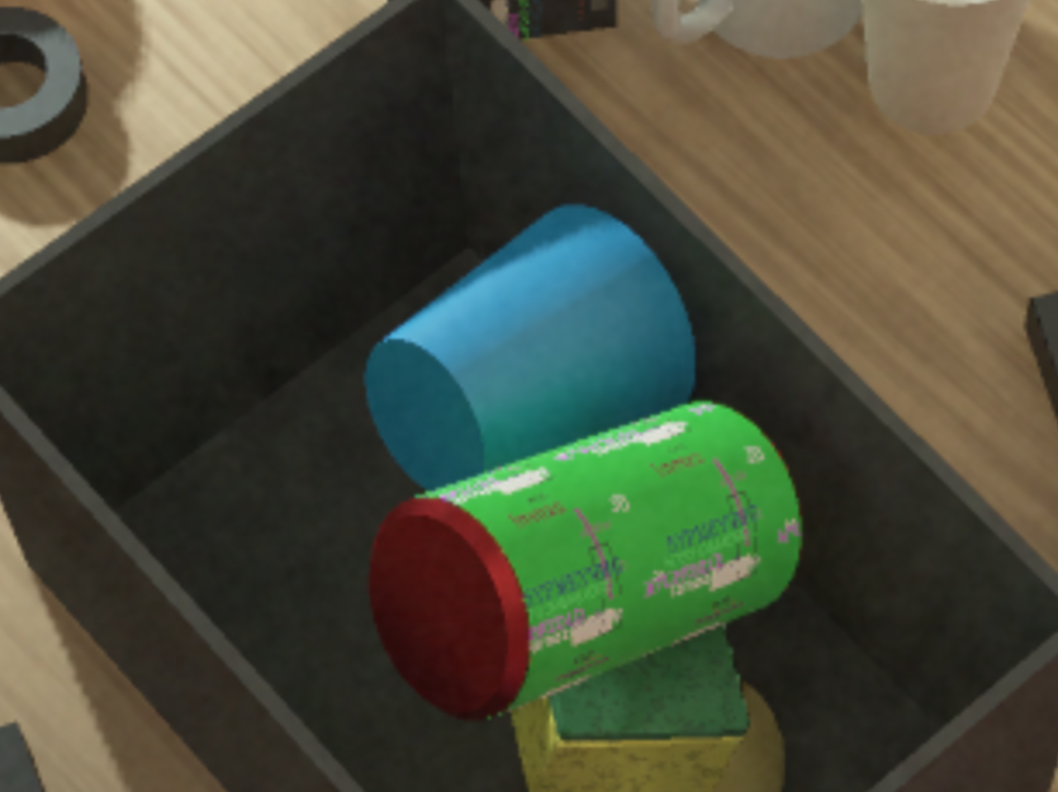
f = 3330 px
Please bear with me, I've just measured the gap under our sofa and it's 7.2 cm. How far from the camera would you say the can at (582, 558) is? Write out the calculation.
Actual span ≈ 13.2 cm
Edge pixels: (378, 633), (792, 488)
Span in pixels = √((792 - 378)² + (633 - 488)²) = 439 px
Depth = focal length · actual span / span in pixels = 3330 · 13.2 / 439 = 100.1 cm
